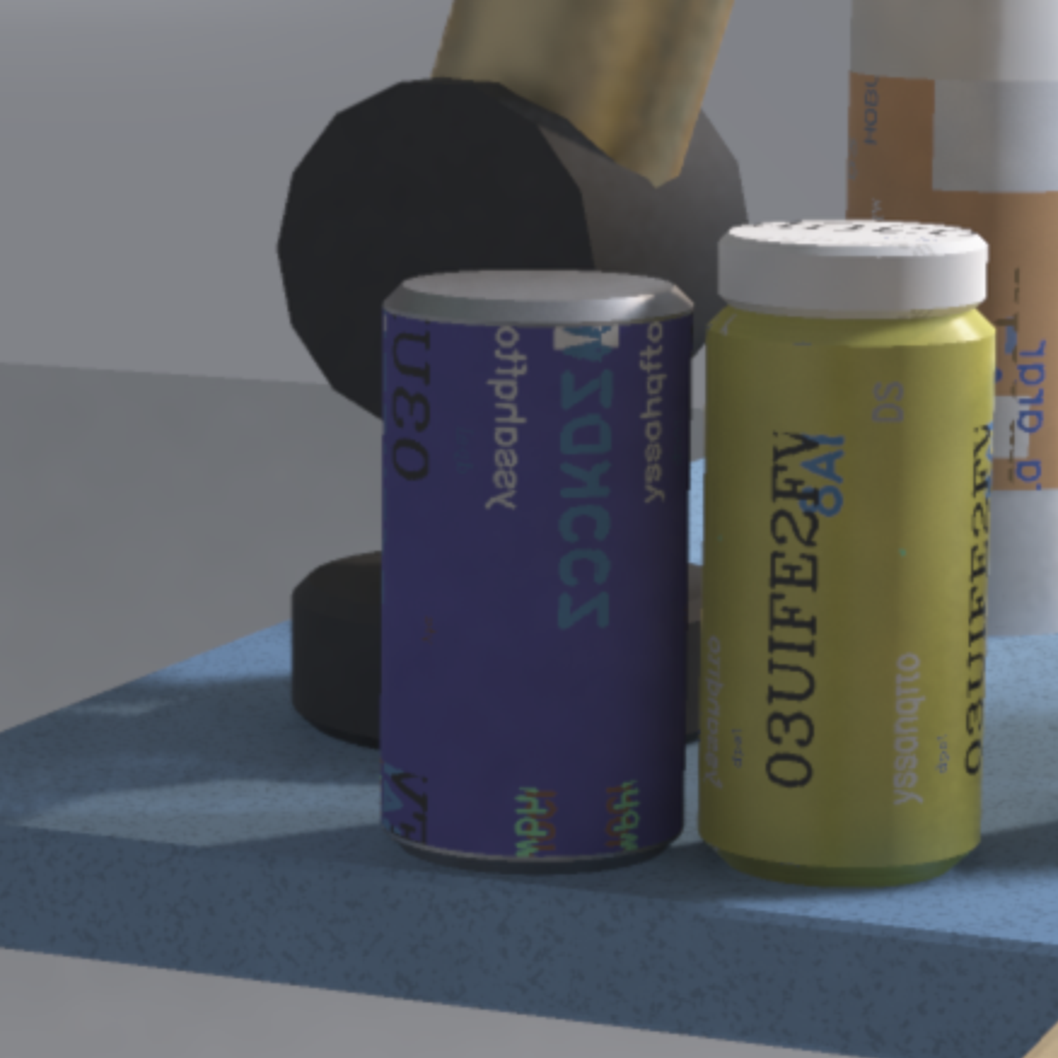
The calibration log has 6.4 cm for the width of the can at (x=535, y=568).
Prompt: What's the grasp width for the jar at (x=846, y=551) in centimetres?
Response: 5.8 cm.

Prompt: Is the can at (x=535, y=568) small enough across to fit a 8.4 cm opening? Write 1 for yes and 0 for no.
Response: 1

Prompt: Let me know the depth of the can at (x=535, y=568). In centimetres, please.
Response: 90.8 cm.

